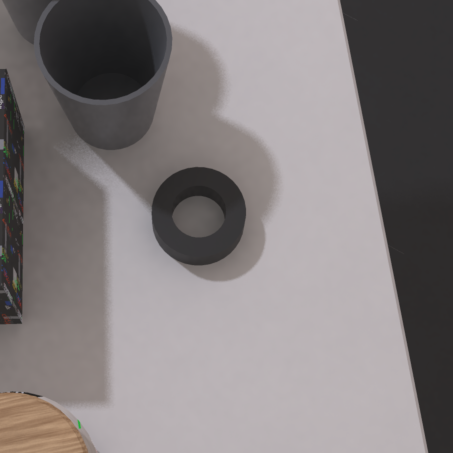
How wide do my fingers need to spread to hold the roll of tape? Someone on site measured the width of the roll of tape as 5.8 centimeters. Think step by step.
Actual size ≈ 5.8 cm (as stated)
No estimate is needed, so the answer is 5.8 cm.
